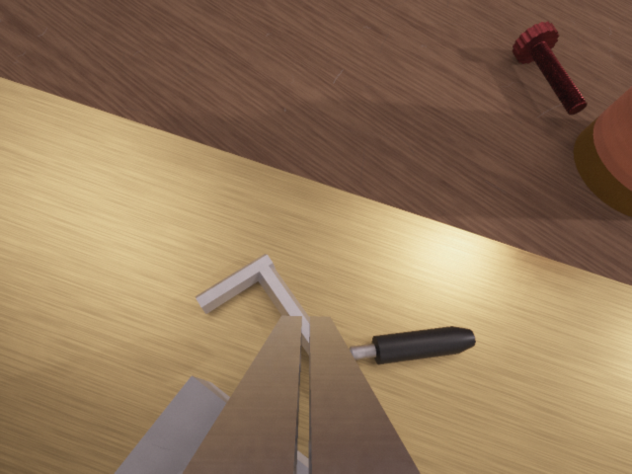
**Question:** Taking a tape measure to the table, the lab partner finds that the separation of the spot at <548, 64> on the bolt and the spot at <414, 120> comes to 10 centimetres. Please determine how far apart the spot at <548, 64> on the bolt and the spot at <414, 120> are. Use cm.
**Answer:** 10

